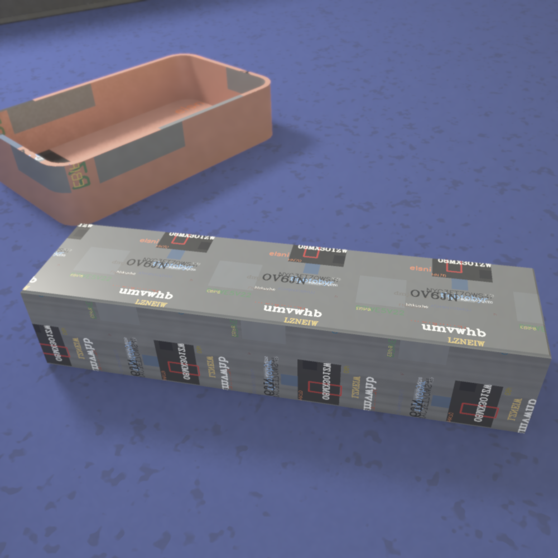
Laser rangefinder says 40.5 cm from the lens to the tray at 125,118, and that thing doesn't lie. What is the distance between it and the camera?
The depth is 40.5 cm.
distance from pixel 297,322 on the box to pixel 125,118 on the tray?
Straight line: 27.1 cm.
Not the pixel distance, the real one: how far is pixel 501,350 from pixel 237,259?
I get 9.5 cm.
